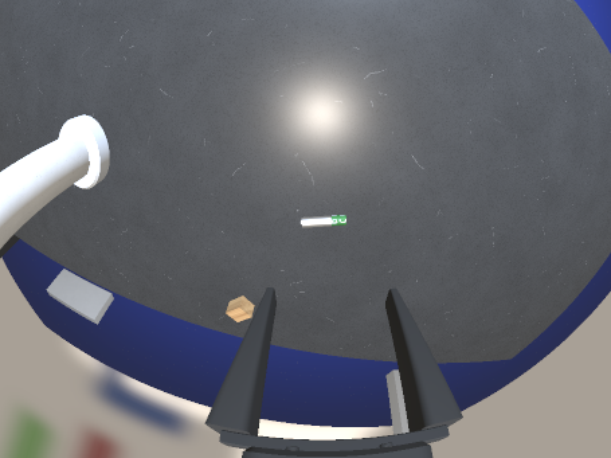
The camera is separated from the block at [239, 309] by 30 centimeters.
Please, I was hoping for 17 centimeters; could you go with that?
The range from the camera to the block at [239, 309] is 30 centimeters.
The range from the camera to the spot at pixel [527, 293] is 30 centimeters.
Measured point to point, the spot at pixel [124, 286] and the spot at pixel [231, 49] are 40 centimeters apart.
